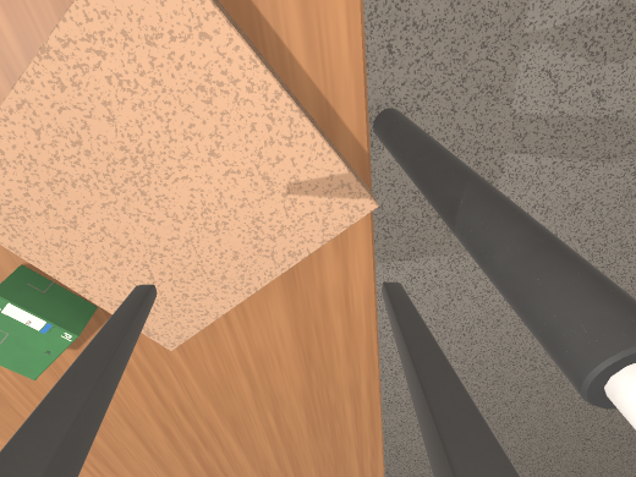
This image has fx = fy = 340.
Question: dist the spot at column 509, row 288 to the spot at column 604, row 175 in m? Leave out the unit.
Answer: 1.051

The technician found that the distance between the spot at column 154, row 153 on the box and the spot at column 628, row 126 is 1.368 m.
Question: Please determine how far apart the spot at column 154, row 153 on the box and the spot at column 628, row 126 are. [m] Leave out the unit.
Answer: 1.368

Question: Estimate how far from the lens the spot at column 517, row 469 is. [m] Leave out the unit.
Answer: 2.219

